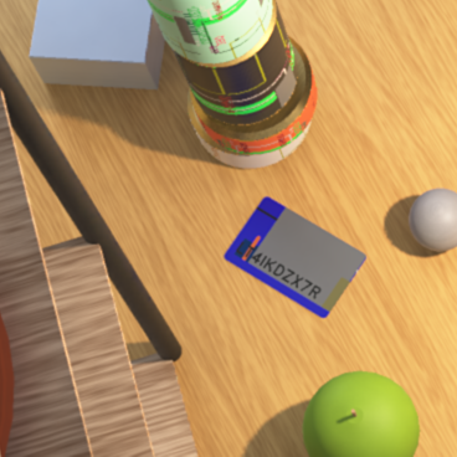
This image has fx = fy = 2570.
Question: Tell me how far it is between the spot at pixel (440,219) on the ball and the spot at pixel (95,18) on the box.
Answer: Approximately 0.29 m

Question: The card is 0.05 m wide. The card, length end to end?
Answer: Approximately 0.08 m

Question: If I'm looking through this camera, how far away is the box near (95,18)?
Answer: Approximately 1.71 m

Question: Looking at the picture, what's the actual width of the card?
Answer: 0.05 m

